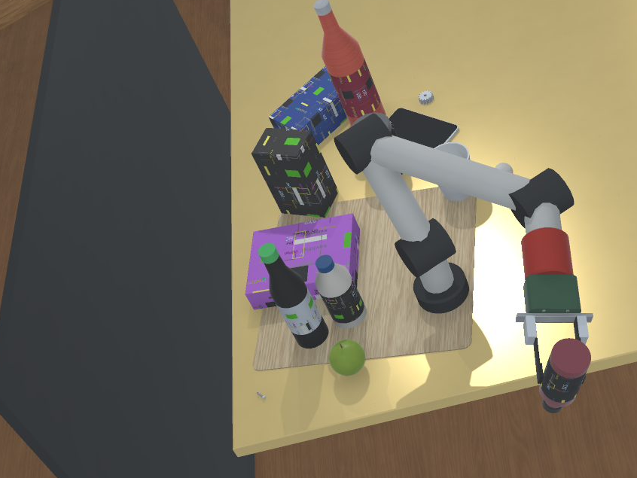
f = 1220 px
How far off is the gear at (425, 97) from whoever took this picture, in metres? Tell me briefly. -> Close to 2.45 meters.
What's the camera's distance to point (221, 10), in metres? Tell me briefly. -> It's about 4.52 meters away.
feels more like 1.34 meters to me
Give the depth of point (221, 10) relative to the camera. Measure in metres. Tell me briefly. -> It's about 4.52 meters away.
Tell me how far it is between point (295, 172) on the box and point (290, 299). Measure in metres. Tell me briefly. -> About 0.32 meters, straight-line.
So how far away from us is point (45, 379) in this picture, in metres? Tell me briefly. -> It's 2.06 meters away.
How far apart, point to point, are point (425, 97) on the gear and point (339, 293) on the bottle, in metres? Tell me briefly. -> ~0.57 meters
